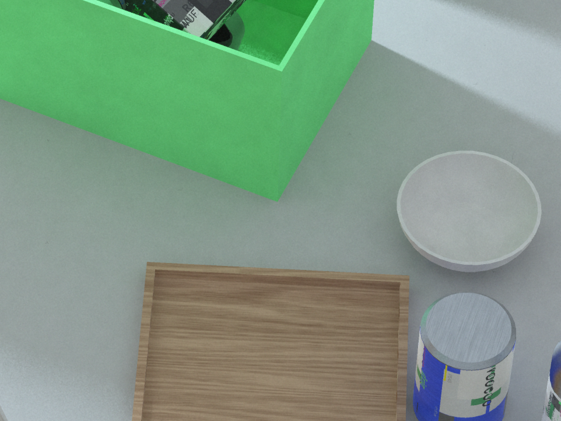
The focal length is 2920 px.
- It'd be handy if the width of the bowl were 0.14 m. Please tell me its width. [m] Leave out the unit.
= 0.12
